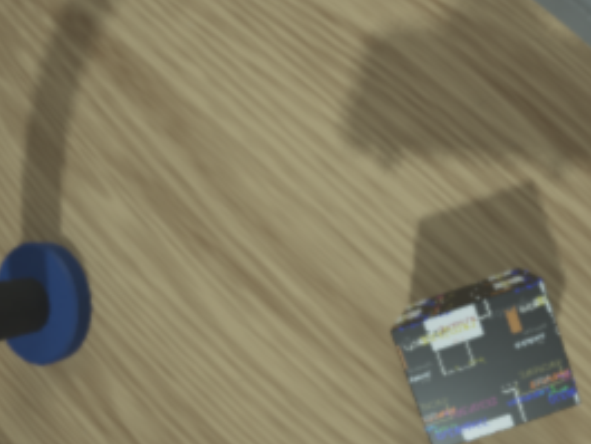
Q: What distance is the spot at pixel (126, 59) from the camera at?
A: 39.8 centimetres
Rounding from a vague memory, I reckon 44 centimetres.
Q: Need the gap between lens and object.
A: 39.8 centimetres
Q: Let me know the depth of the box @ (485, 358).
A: 23.1 centimetres
